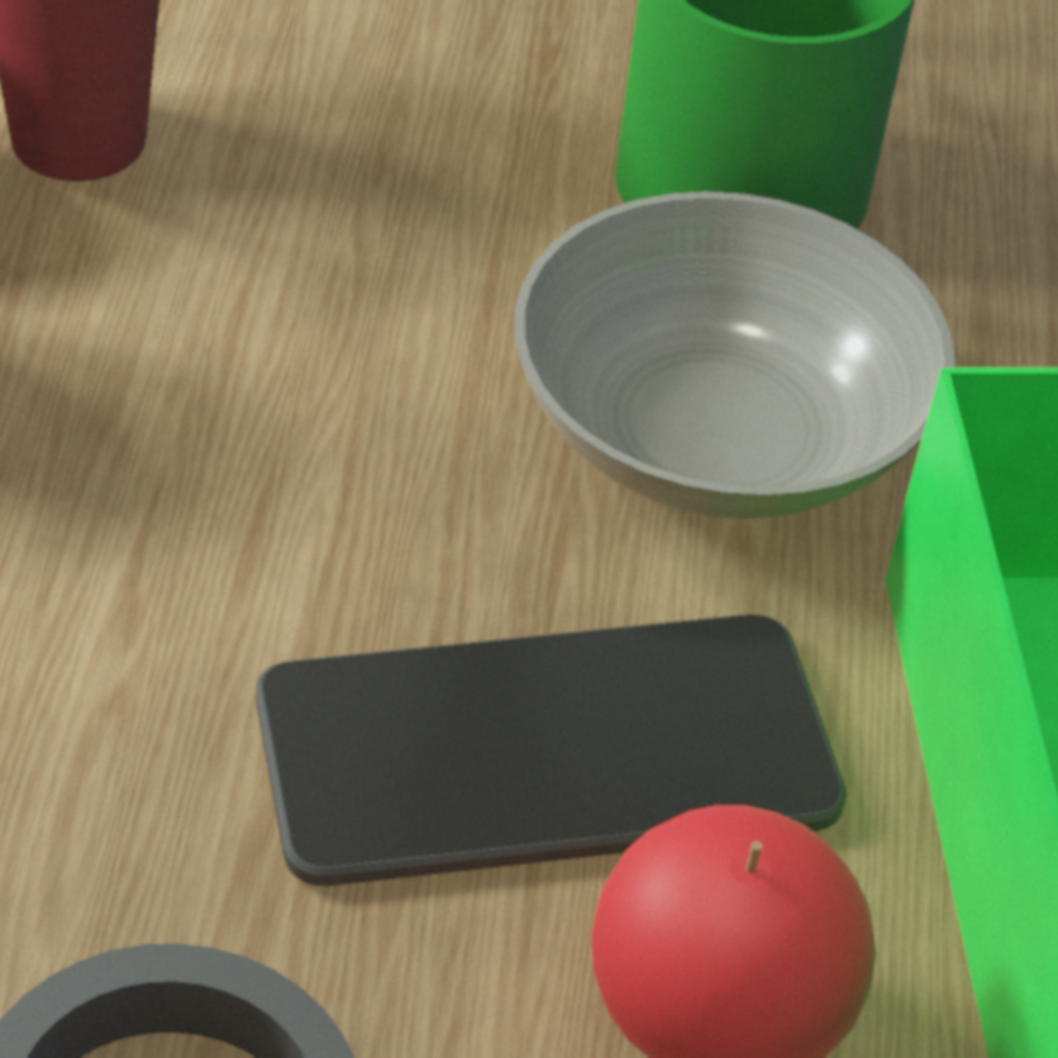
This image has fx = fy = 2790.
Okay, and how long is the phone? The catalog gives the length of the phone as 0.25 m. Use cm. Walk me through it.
True size = 25.0 cm (given)
There's nothing to calculate: the length is 25.0 cm.
